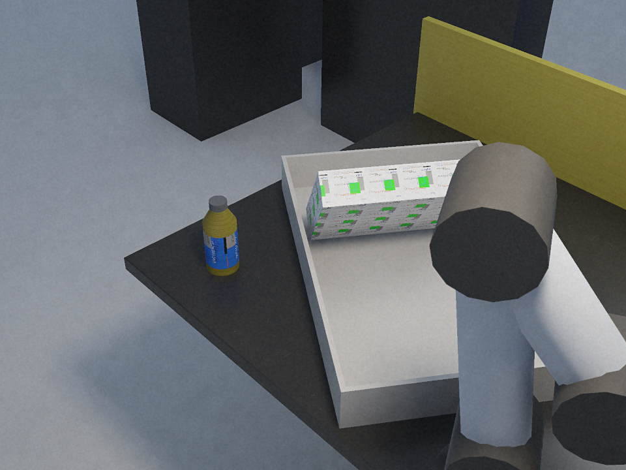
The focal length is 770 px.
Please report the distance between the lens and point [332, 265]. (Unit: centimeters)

134.7 cm

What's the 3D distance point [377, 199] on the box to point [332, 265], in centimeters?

17.7 cm

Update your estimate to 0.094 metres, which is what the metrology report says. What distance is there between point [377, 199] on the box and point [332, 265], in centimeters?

9.4 cm

